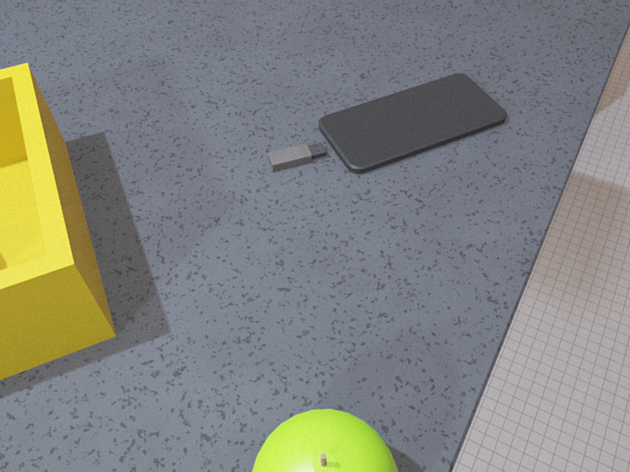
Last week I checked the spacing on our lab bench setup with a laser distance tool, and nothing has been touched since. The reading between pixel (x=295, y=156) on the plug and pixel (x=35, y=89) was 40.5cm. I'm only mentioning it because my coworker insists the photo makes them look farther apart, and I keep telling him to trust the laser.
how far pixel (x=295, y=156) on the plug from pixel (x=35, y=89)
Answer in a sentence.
As the crow flies, pixel (x=295, y=156) on the plug to pixel (x=35, y=89) is 40.5cm.

